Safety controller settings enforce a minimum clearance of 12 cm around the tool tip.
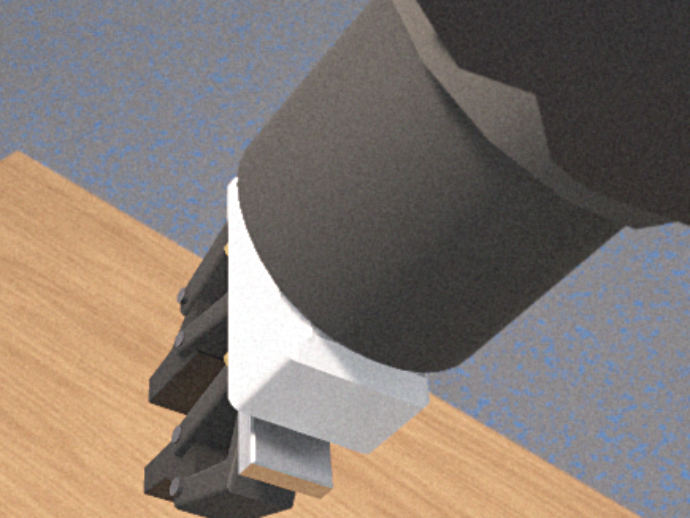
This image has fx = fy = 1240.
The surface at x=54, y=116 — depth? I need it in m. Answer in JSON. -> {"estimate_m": 2.338}
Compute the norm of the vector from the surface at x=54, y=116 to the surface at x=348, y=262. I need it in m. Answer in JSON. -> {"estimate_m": 2.179}
